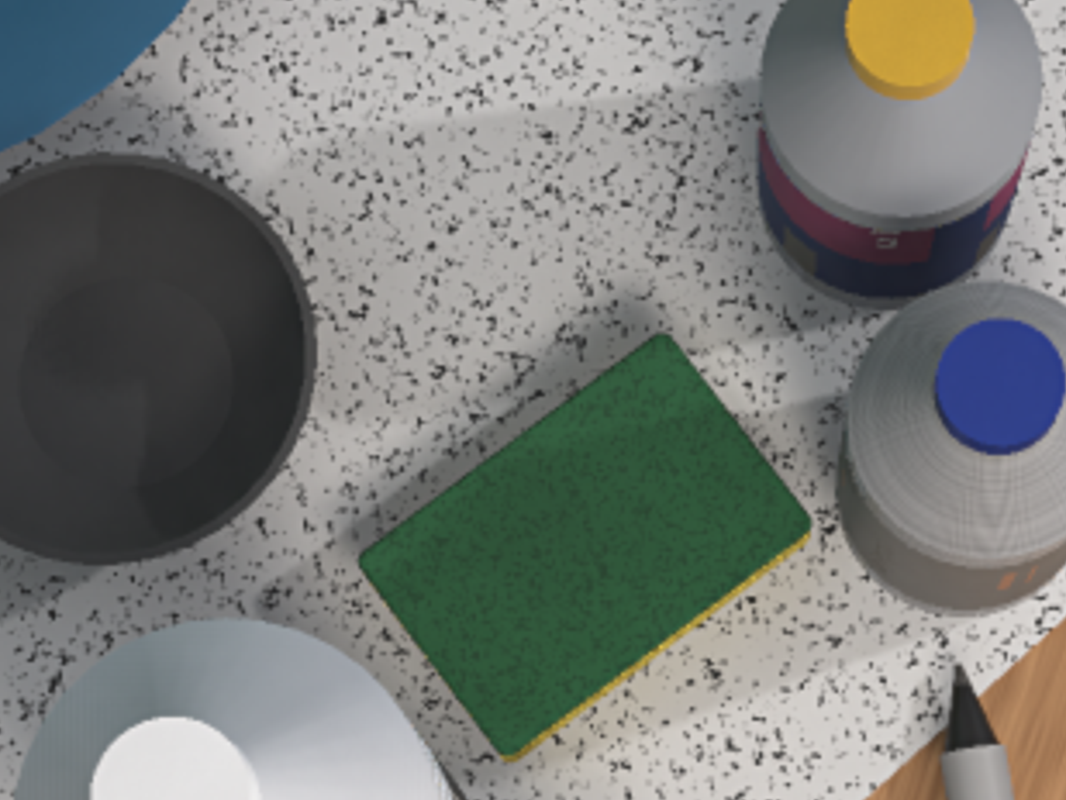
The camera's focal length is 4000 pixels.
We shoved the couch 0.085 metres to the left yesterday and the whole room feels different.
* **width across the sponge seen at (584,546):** 0.068 metres
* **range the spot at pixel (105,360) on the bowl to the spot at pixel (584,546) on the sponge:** 0.142 metres
